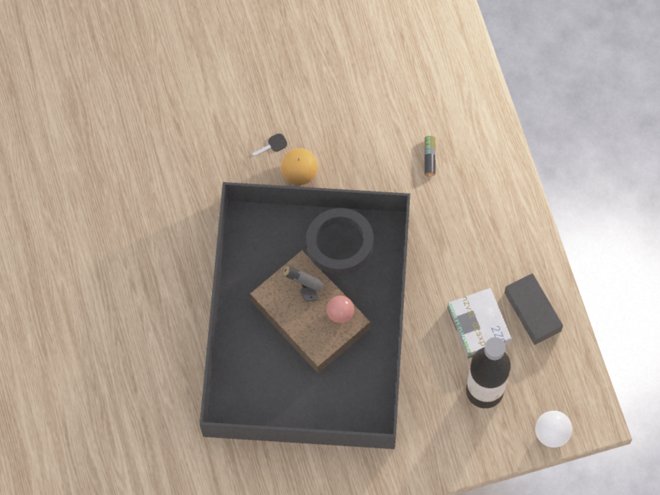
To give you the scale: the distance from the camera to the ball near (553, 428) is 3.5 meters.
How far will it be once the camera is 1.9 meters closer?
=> 1.6 meters
